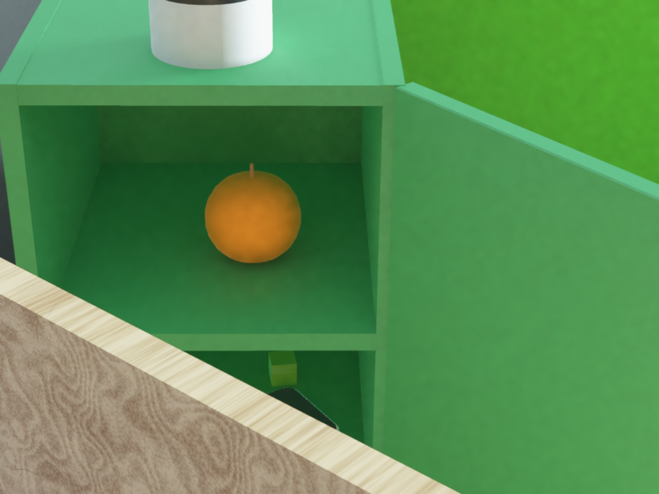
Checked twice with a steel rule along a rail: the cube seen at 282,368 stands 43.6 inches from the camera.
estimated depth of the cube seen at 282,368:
43.6 inches
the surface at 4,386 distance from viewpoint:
23.7 inches
